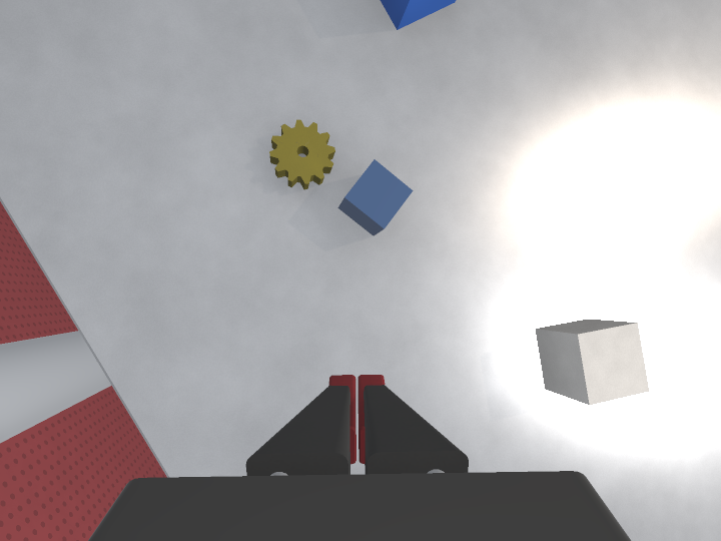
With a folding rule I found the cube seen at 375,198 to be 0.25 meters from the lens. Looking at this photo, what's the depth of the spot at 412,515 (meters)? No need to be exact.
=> approximately 0.08 meters
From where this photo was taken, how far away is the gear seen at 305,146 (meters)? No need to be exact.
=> approximately 0.26 meters
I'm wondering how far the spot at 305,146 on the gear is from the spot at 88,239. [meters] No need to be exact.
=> approximately 0.14 meters
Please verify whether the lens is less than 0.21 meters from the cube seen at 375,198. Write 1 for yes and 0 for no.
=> 0
